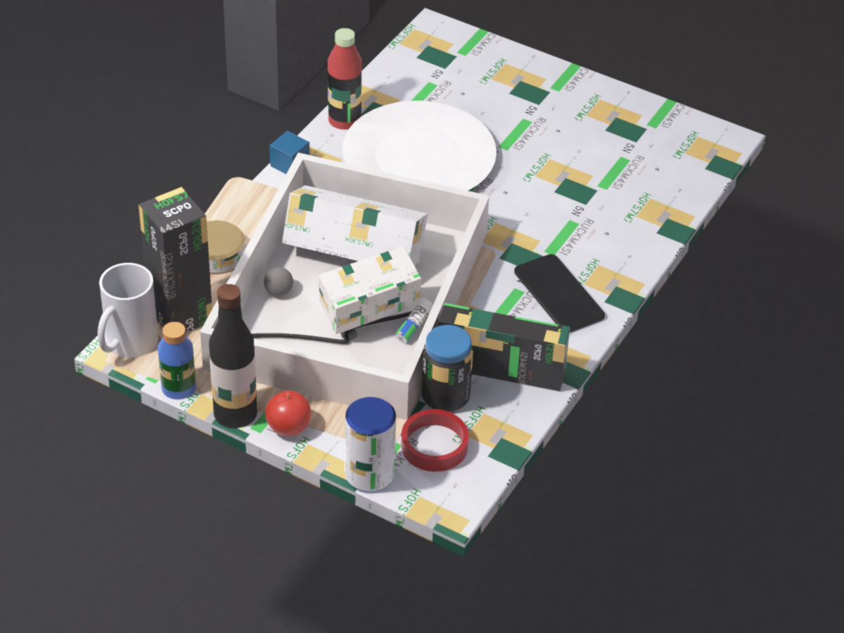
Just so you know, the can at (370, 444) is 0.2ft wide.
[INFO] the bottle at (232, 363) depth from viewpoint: 8.3ft
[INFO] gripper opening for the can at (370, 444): 0.2ft
